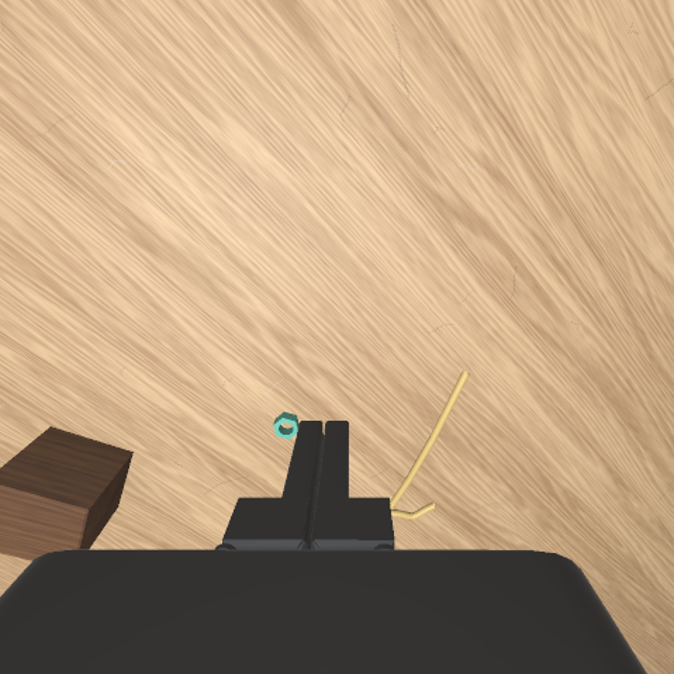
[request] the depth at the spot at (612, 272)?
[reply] 18.9 centimetres
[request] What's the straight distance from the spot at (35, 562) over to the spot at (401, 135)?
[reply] 18.3 centimetres
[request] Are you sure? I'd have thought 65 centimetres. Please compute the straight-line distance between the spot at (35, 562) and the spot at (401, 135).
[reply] 18.3 centimetres
